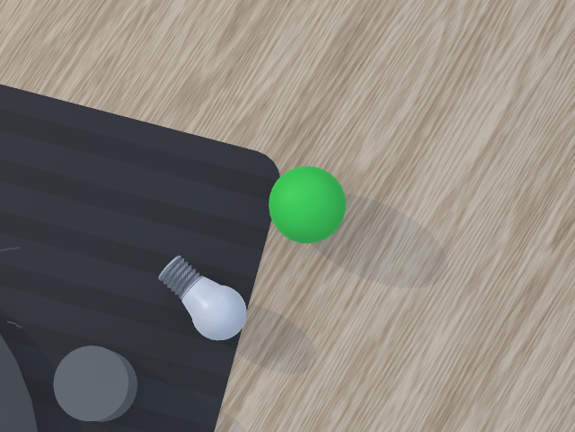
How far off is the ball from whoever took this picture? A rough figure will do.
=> Maybe 61 cm.
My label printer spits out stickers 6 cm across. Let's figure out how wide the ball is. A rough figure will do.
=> The ball: about 4 cm.
